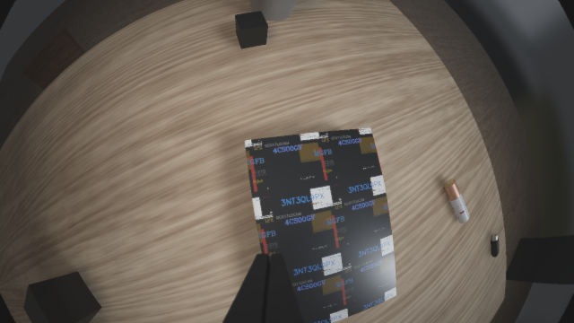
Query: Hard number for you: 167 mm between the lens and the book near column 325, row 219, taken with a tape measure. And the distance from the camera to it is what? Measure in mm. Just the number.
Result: 167
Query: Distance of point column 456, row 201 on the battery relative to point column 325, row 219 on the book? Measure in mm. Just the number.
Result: 230
